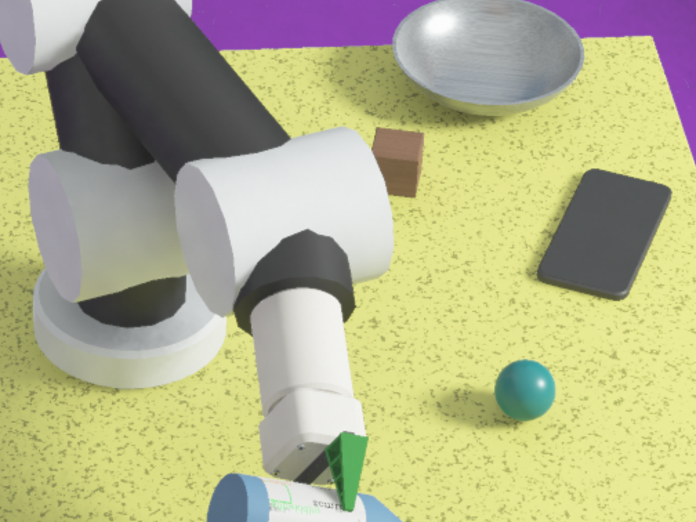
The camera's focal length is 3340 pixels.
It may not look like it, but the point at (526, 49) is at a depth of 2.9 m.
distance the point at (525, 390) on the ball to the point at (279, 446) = 0.27 m.
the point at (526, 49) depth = 2.9 m.
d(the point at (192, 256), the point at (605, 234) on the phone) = 0.42 m.
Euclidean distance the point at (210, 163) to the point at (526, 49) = 0.59 m.
